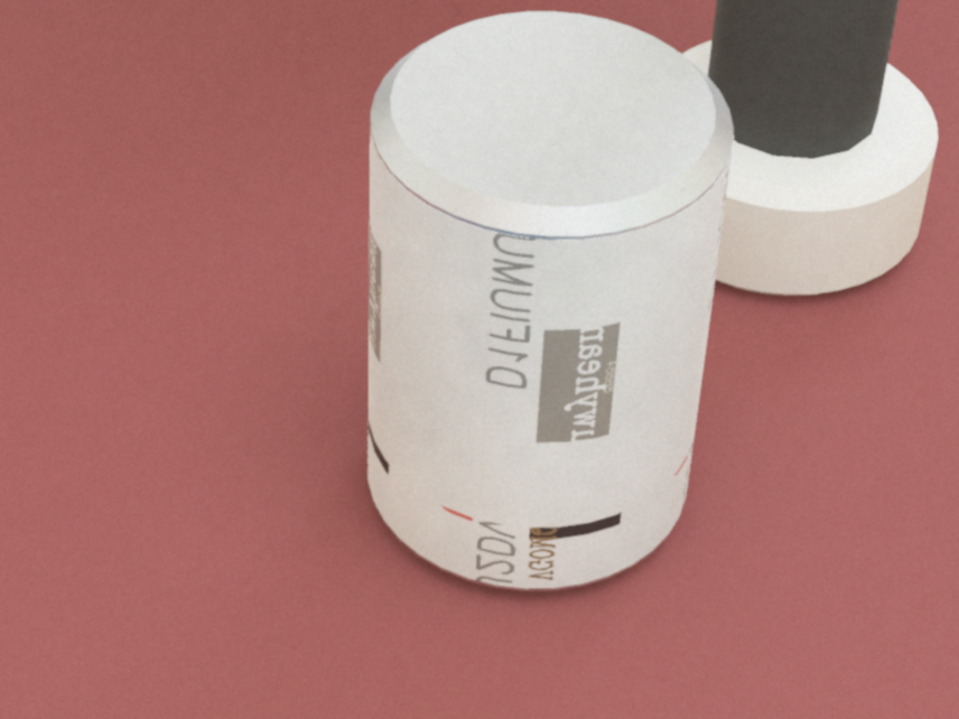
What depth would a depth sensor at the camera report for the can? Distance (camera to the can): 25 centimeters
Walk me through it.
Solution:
Distance from the camera ≈ 25.0 cm (from the question)
So the depth is 25.0 cm.
